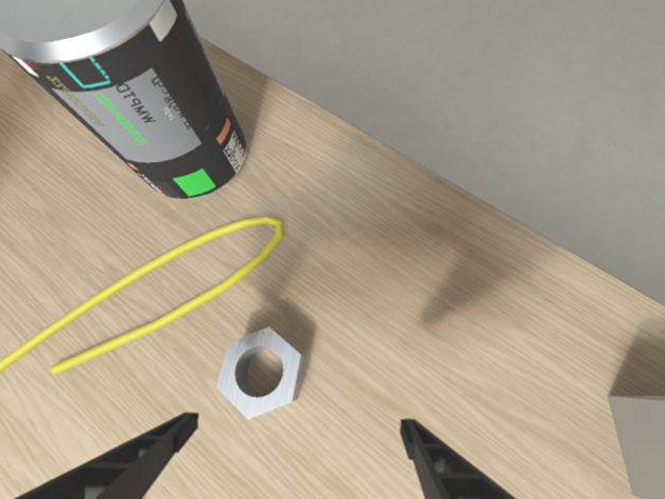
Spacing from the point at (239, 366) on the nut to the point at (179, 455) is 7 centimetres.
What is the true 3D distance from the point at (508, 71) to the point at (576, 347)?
197 centimetres.
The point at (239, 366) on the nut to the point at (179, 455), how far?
7 centimetres.
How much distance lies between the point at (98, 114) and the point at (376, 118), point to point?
164 centimetres.
